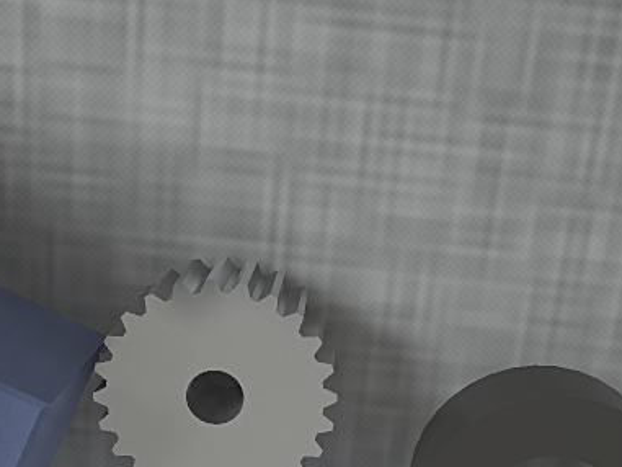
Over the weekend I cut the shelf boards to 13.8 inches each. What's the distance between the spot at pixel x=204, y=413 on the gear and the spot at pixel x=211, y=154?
roughly 2.2 inches
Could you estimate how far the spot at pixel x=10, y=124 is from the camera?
roughly 7.8 inches
